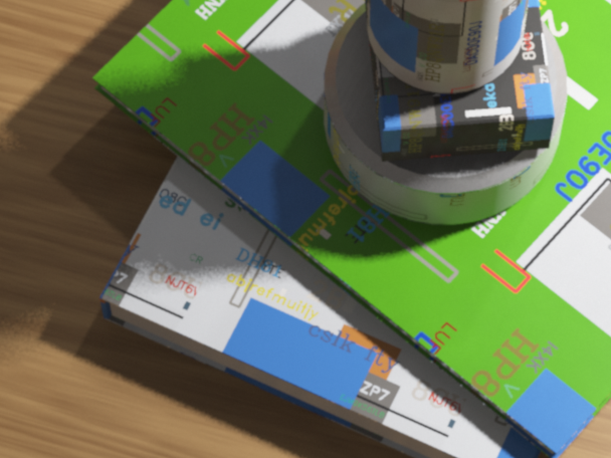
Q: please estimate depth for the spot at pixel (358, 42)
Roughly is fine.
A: 89cm
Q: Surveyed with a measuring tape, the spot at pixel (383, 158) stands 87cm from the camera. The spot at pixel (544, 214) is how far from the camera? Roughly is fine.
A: 90cm
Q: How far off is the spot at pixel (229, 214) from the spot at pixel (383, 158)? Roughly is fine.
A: 7cm
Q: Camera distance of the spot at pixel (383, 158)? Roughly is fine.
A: 87cm
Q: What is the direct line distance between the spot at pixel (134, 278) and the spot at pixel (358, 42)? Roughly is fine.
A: 12cm
